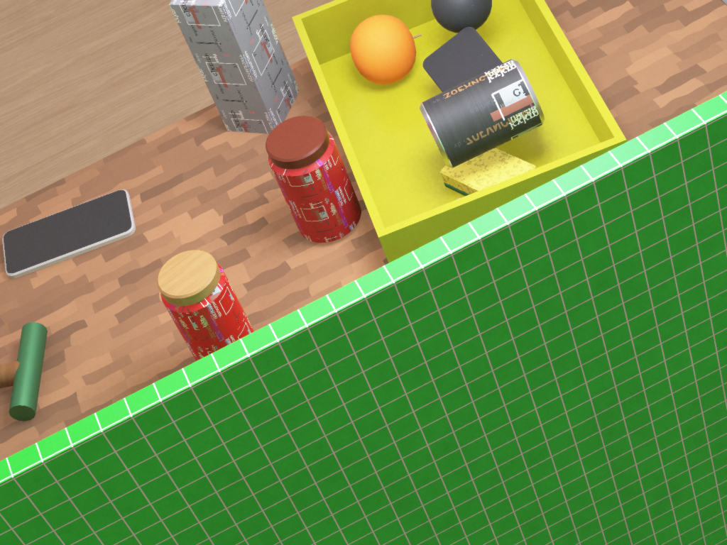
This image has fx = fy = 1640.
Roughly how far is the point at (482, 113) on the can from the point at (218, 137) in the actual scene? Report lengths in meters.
0.38 m
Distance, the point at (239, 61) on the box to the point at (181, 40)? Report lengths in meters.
1.6 m
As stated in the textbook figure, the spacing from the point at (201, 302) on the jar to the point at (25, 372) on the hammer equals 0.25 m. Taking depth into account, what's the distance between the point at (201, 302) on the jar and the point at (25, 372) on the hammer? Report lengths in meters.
0.25 m
